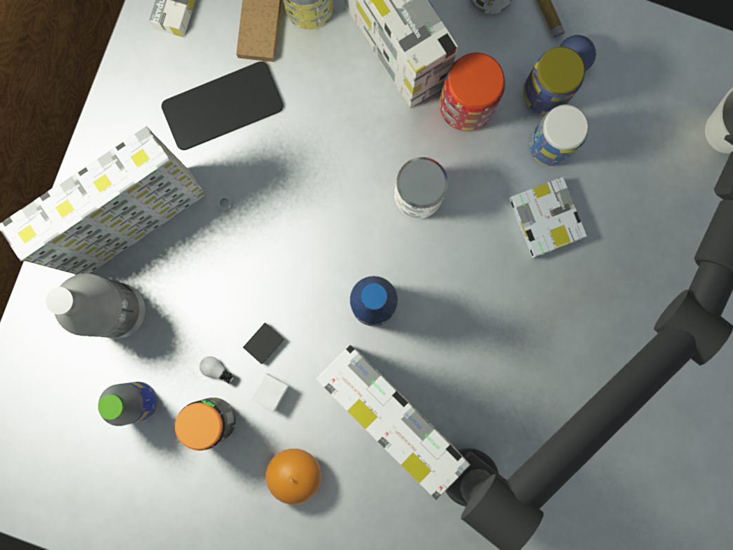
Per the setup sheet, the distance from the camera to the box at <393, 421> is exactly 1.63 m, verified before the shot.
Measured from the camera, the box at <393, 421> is 1.63 m away.
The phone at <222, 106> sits 2.01 m from the camera.
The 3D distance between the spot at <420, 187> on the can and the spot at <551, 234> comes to 0.26 m.
